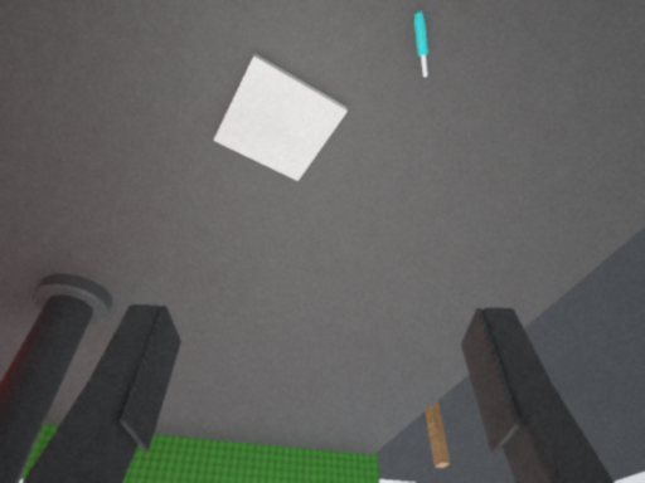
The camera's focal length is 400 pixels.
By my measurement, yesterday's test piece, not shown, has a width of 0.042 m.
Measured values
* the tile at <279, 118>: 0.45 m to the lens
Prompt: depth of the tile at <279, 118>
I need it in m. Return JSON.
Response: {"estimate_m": 0.45}

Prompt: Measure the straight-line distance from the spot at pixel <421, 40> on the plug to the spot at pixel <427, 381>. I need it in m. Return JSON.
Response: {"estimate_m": 0.779}

